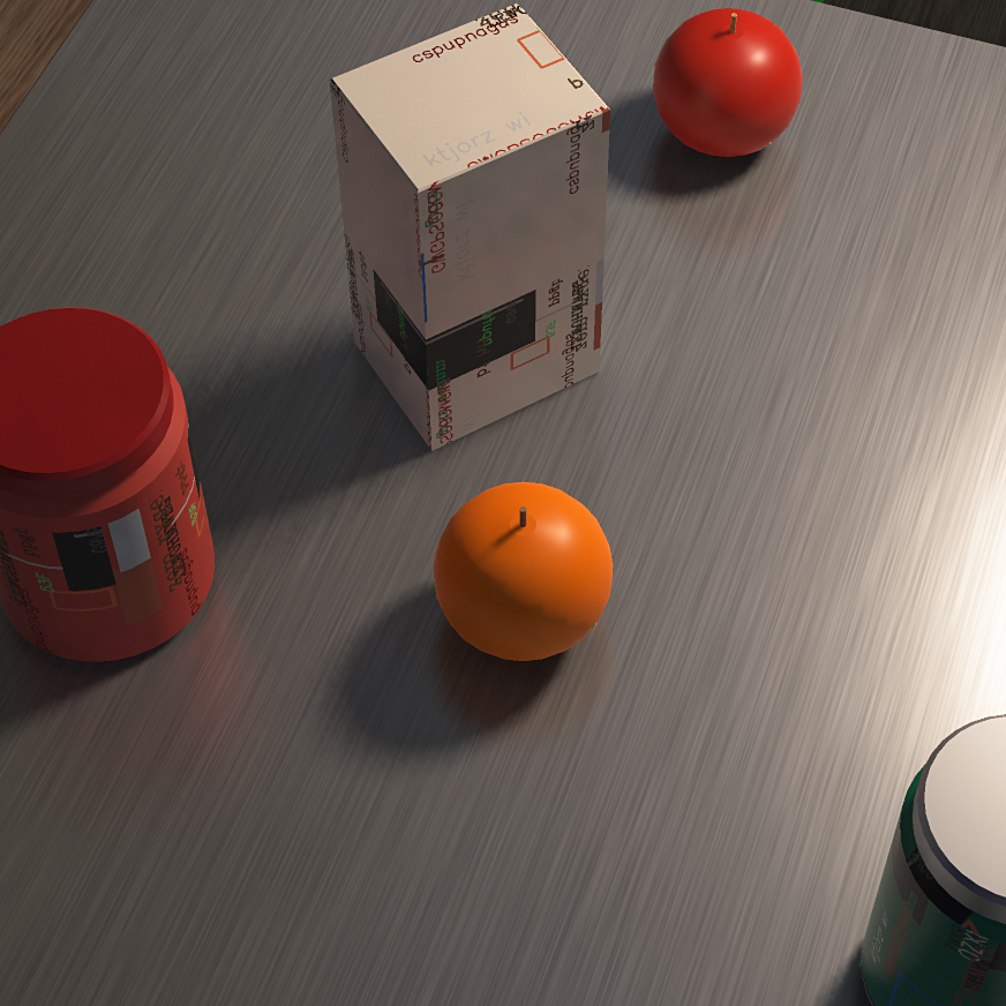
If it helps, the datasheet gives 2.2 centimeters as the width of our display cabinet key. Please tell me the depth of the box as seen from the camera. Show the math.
True size ≈ 10.8 cm
Edges: (345, 239), (605, 214)
Size in the image = √((605 - 345)² + (239 - 214)²) = 261 px
Focal length ≈ 2240 px
Depth = focal length × true size / size in the image = 2240 × 10.8 / 261 = 92.7 cm
